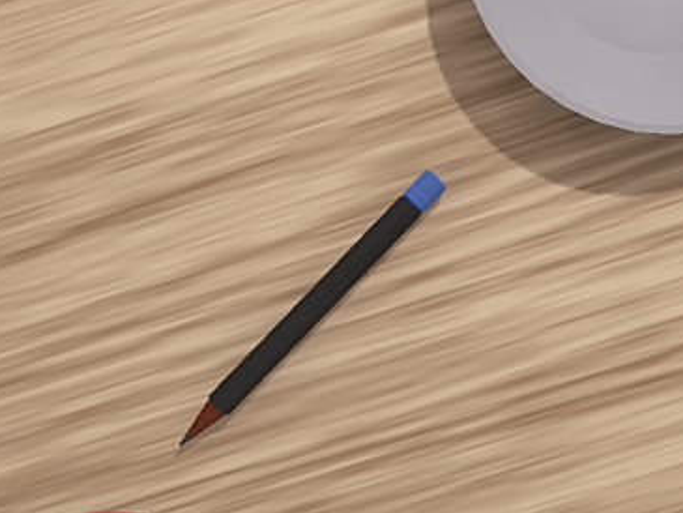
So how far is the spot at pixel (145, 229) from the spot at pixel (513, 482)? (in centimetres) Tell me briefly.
Roughly 17.4 cm.
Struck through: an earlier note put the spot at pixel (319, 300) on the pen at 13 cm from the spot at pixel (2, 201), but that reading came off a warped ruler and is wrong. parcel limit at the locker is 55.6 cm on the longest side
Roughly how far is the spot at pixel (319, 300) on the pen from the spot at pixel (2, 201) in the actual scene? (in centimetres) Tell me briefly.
My estimate is 13.1 cm.
